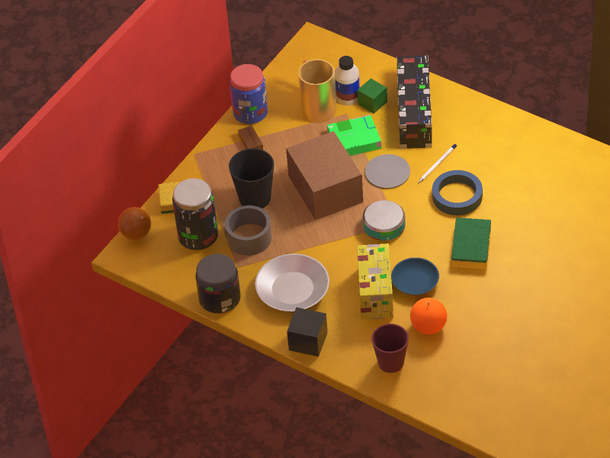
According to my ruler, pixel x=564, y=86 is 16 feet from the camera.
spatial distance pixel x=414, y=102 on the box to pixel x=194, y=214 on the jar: 1.5 feet
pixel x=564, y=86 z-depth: 16 feet
